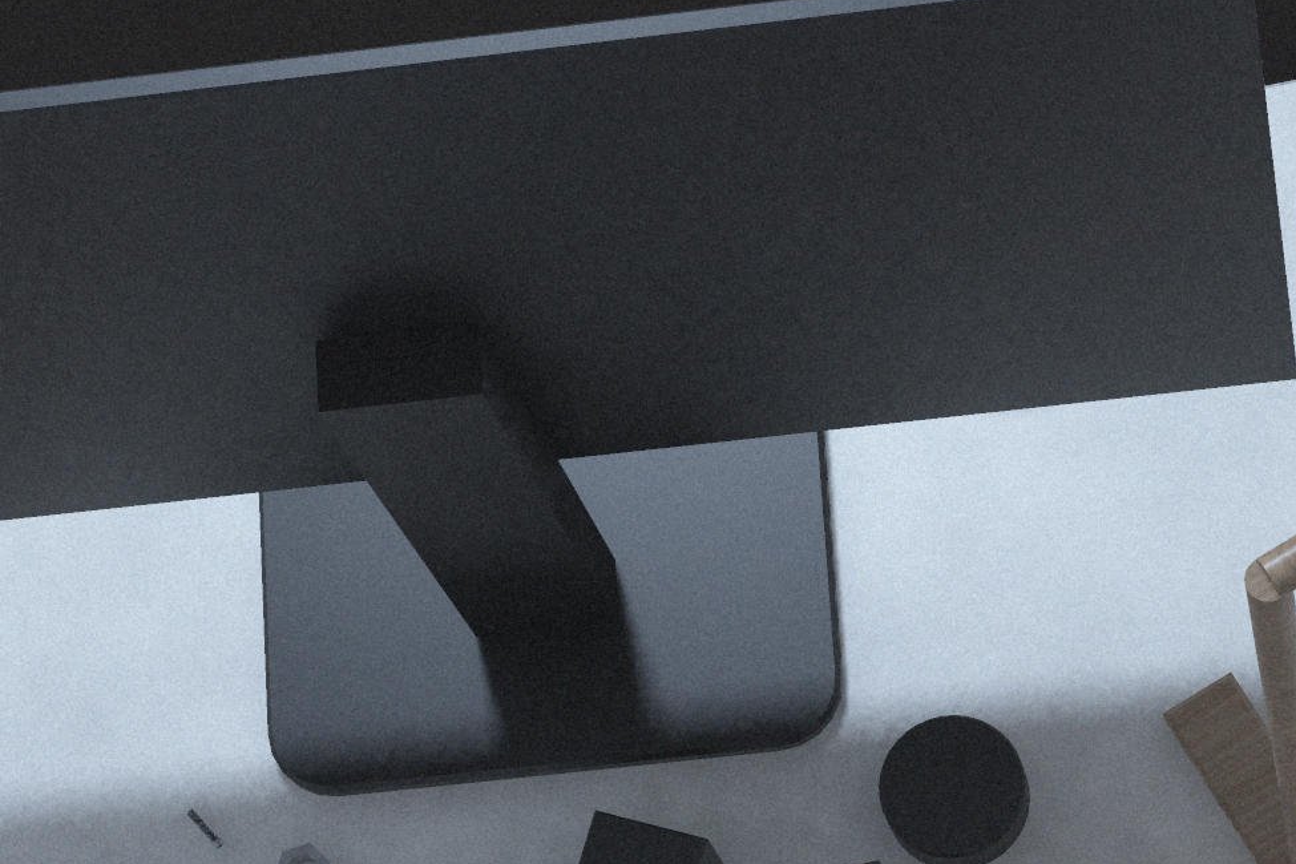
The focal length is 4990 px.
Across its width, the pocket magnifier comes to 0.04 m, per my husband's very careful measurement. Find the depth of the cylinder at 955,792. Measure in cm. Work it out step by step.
Physical size ≈ 5.3 cm
Edges: (890, 824), (1019, 760)
Apparent size = √((1019 − 890)² + (824 − 760)²) = 144 px
Distance = focal length × physical size ÷ apparent size = 4990 × 5.3 ÷ 144 = 183.7 cm
